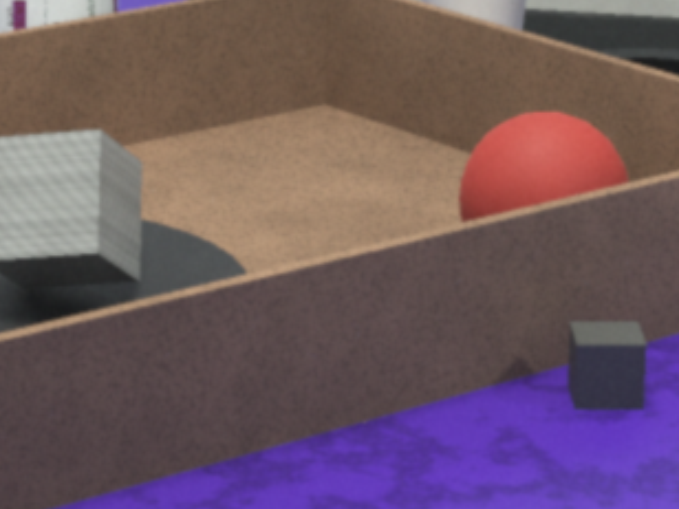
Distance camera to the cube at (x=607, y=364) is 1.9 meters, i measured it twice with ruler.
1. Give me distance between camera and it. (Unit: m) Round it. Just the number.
1.9
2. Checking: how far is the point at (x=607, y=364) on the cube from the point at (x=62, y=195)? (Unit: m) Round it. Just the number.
0.3
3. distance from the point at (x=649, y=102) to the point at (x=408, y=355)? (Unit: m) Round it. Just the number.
0.4
